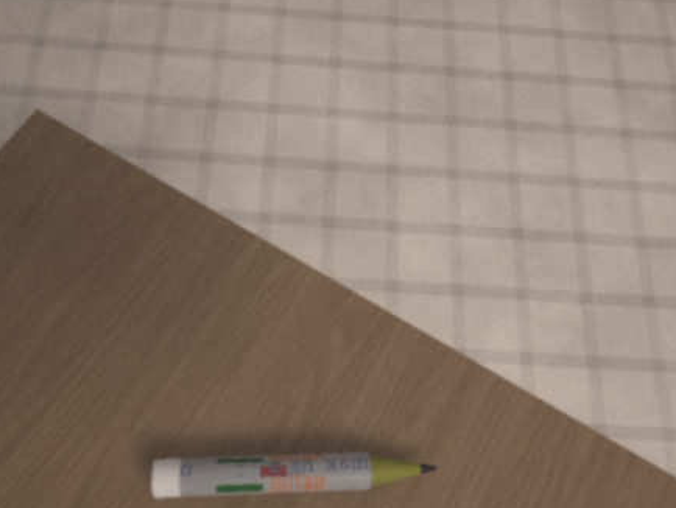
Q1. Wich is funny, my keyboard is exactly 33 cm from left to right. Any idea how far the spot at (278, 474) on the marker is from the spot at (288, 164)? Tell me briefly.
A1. Close to 14.8 cm.

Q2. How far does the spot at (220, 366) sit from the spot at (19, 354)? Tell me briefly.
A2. Just about 8.6 cm.

